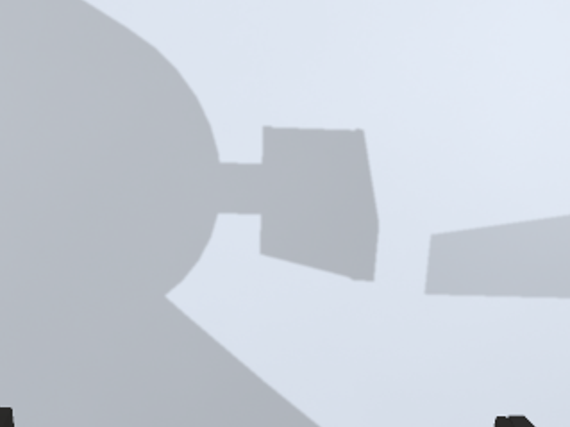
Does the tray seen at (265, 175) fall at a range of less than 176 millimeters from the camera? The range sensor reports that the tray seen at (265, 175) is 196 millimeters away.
no
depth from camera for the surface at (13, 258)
around 206 millimeters
